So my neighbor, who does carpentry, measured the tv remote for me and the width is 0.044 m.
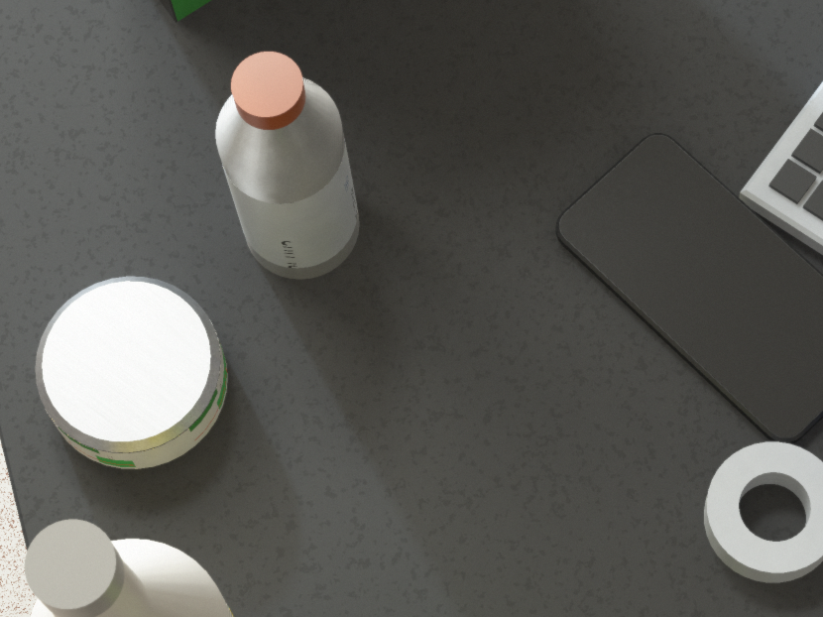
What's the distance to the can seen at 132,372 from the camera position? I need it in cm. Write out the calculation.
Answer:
Real size: about 8.4 cm
Opposite edges: (49, 414), (215, 331)
Apparent size = sqrt((215 - 49)^2 + (414 - 331)^2) = 186 px
Focal length: about 2350 px
Distance from the camera = focal length * real size / apparent size = 2350 * 8.4 / 186 = 106.1 cm
